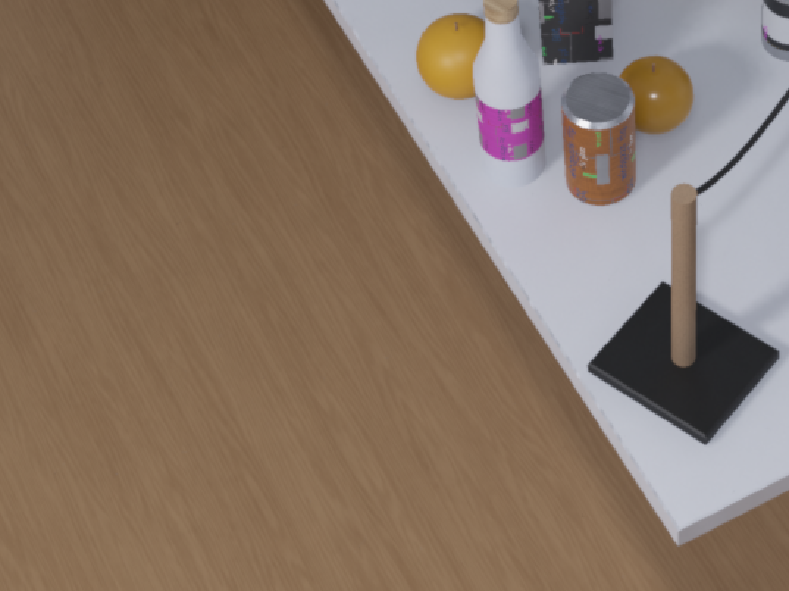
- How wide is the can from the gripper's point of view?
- 0.06 m
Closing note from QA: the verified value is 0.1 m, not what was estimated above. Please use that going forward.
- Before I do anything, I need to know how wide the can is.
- 0.1 m
